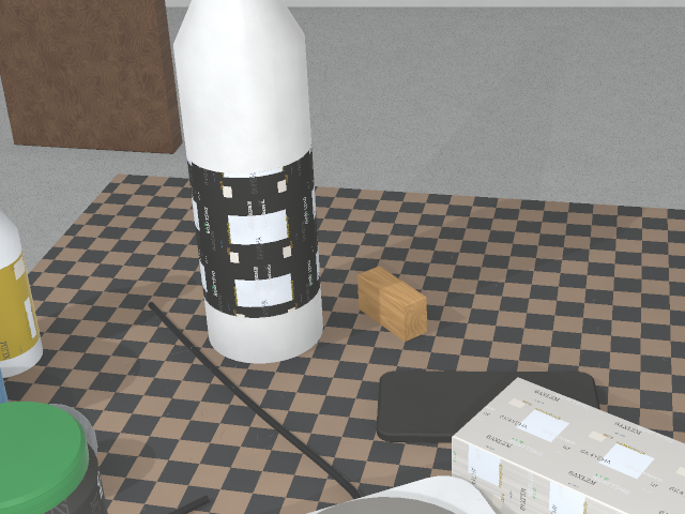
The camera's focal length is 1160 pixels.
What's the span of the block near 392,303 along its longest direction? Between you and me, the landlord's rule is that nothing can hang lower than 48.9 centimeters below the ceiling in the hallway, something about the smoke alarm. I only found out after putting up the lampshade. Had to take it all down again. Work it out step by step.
Distance ≈ 88.1 cm
Opposite edges: (357, 280), (426, 326)
Span in pixels = sqrt((426 - 357)^2 + (326 - 280)^2) = 83 px
Real span = distance * span in pixels / focal length = 88.1 * 83 / 1160 = 6.3 cm
